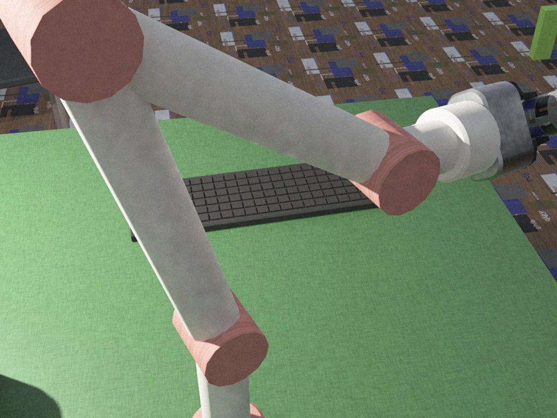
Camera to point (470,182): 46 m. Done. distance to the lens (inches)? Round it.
About 46 inches, going by the photo. Is 46 m a typo?
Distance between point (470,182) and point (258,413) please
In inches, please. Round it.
23 inches
